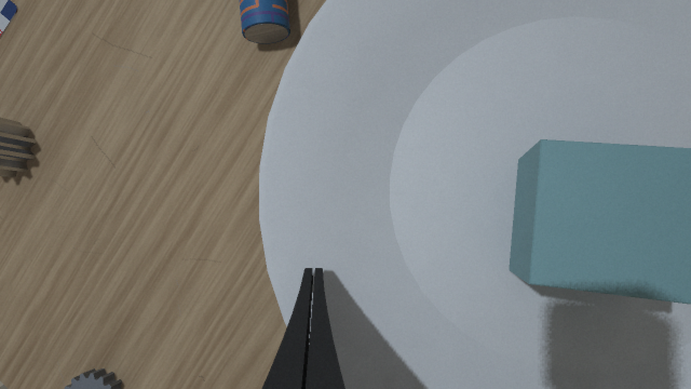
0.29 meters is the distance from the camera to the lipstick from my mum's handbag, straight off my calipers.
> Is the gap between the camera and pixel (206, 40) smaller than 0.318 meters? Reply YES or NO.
YES
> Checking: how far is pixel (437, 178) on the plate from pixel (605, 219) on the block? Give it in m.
0.067 meters
